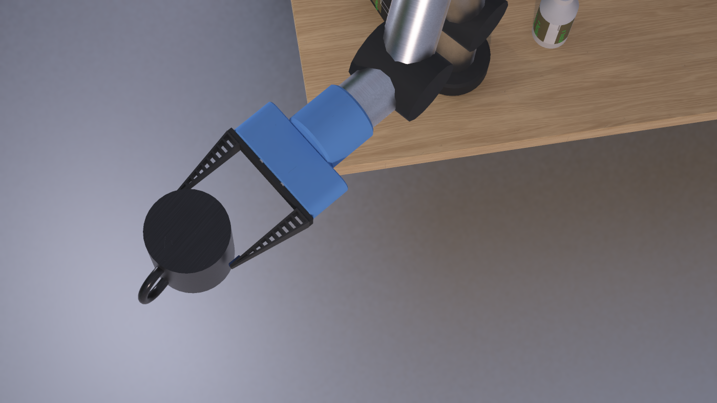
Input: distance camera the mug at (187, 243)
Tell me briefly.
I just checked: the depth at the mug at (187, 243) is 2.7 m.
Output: Depth: 2.7 m.
